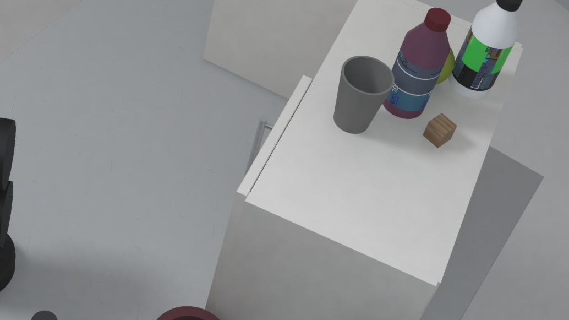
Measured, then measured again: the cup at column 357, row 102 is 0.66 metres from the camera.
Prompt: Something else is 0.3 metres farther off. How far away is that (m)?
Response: 0.96 metres.

